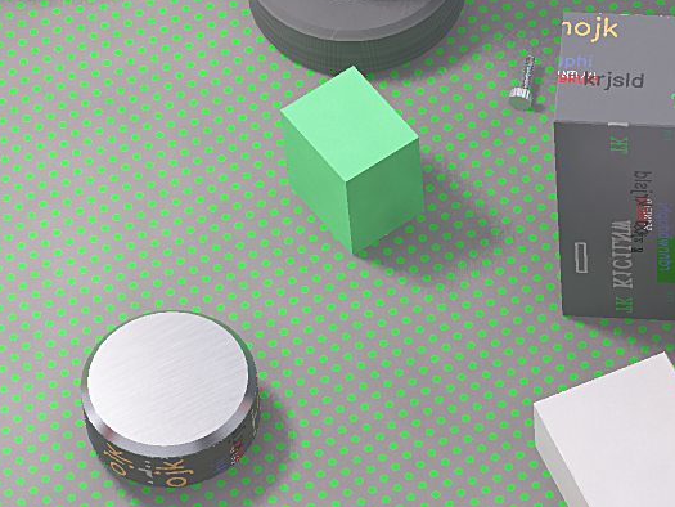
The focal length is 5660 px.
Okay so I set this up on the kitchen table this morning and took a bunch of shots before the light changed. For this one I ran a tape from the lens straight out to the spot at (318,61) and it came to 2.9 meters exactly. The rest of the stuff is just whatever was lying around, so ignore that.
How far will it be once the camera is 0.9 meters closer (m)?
That would be 2 meters.
